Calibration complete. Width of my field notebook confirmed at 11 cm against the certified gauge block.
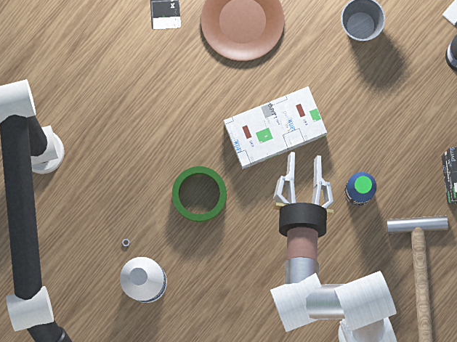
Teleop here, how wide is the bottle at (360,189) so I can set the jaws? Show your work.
Depth ≈ 404.5 cm
Edge pixels: (350, 178), (370, 199)
Span in pixels = √((370 - 350)² + (199 - 178)²) = 29 px
Focal length ≈ 2260 px
Real span = depth × span in pixels / focal length = 404.5 × 29 / 2260 = 5.2 cm
